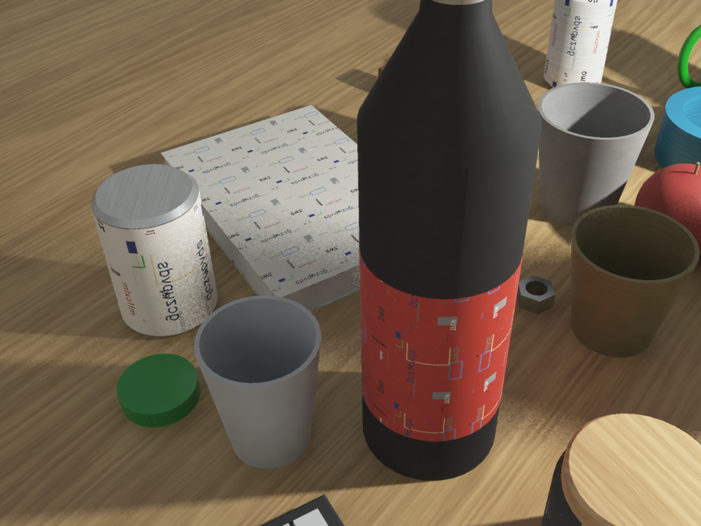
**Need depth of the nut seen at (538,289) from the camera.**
approximately 631 mm

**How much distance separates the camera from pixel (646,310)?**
approximately 542 mm

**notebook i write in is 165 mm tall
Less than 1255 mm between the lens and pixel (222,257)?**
yep

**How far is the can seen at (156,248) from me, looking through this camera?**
approximately 550 mm

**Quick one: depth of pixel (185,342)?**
approximately 604 mm

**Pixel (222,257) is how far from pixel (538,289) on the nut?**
approximately 258 mm

